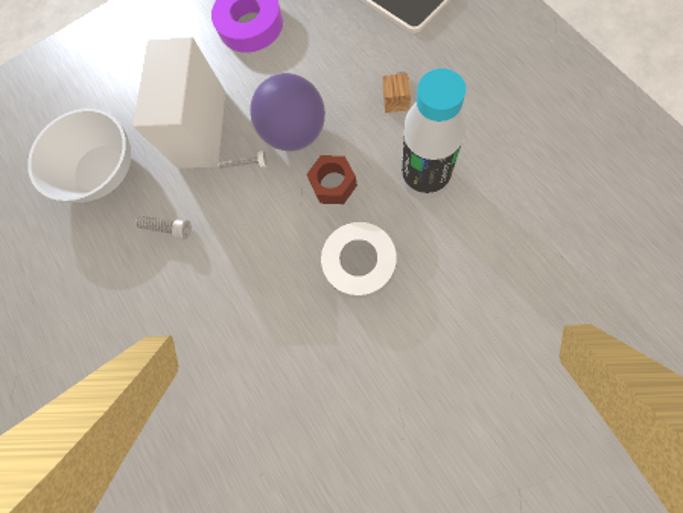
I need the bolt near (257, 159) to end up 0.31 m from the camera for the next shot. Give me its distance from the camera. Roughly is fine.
0.39 m.
